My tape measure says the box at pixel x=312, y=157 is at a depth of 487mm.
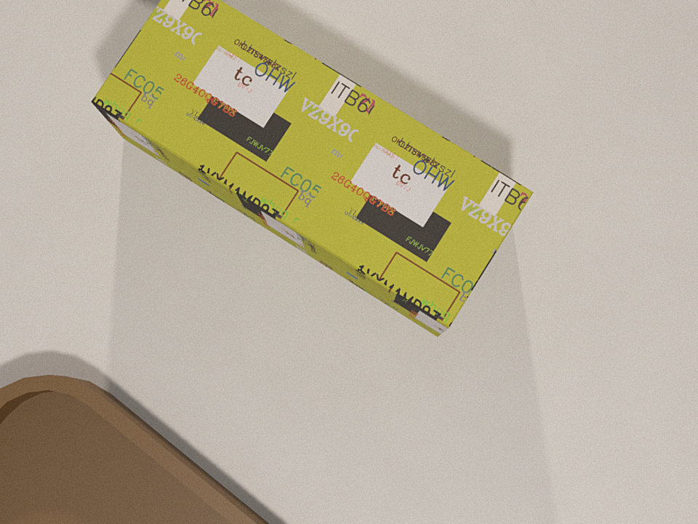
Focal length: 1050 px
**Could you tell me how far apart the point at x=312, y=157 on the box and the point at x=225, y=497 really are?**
It comes to 169mm.

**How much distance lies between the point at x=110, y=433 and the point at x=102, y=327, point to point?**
I get 54mm.

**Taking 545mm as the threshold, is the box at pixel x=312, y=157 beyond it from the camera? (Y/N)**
N

